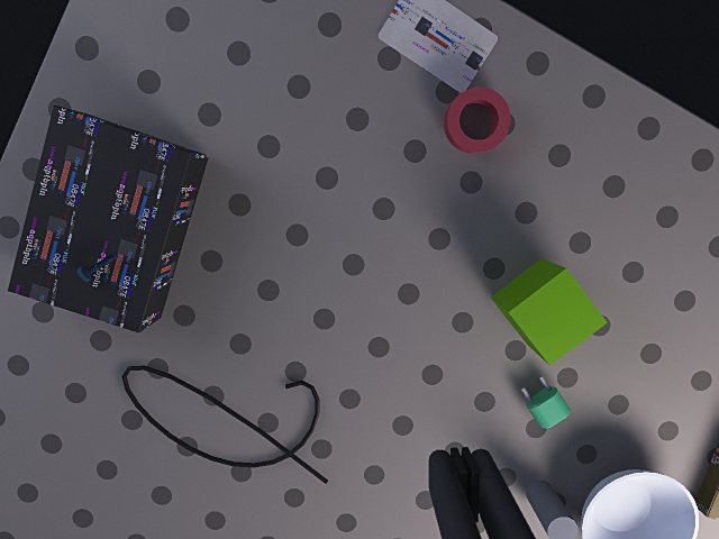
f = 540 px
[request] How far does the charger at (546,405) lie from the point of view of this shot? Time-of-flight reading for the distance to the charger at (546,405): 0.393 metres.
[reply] 0.393 metres.
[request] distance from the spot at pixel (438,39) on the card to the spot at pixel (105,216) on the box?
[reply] ~0.249 metres.
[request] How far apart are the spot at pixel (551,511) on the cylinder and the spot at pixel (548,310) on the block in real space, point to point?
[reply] ~0.15 metres.
